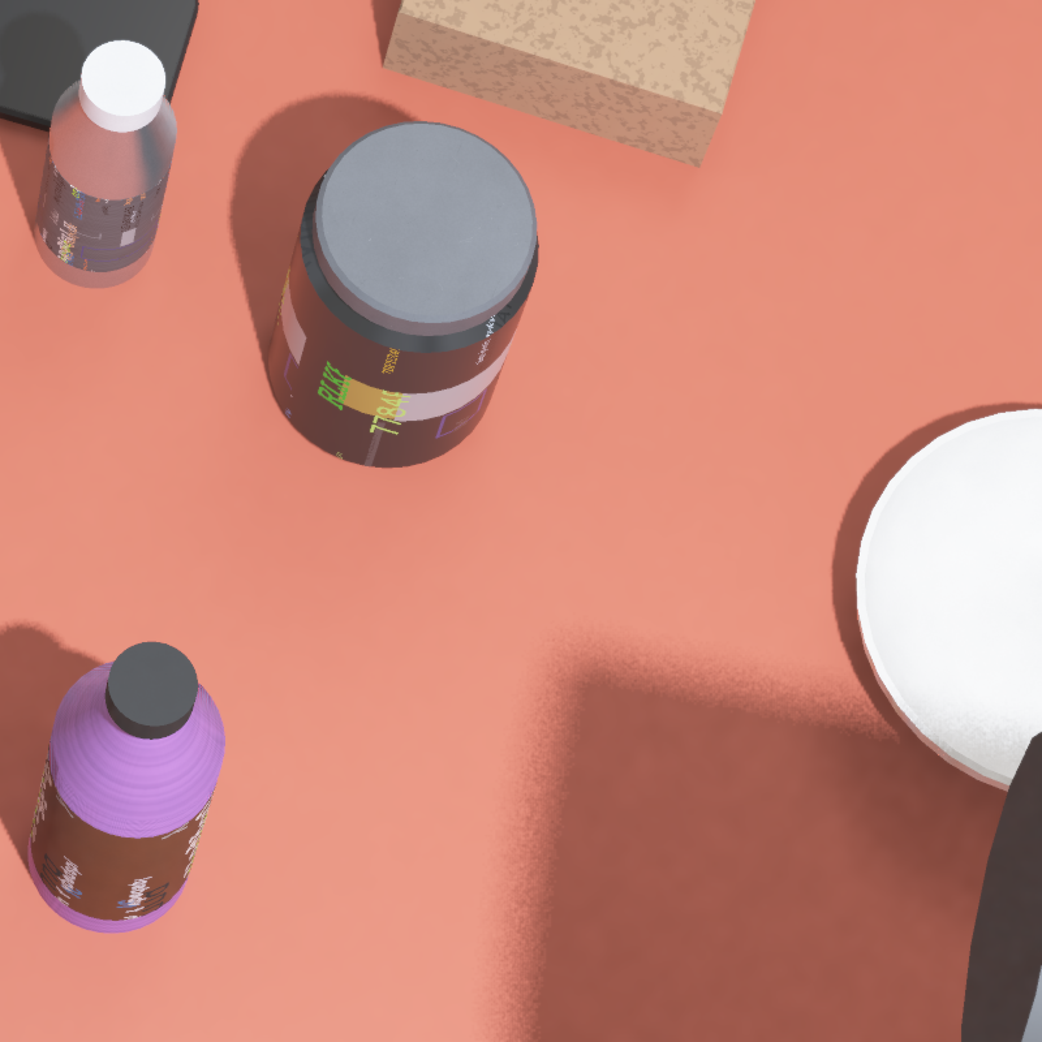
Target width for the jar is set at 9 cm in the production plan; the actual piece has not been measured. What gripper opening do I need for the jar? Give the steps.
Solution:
Depth ≈ 196.0 cm
Edge pixels: (291, 264), (517, 325)
Apparent span = √((517 − 291)² + (325 − 264)²) = 234 px
Focal length ≈ 5490 px
Physical span = depth × apparent span / focal length = 196.0 × 234 / 5490 = 8.4 cm
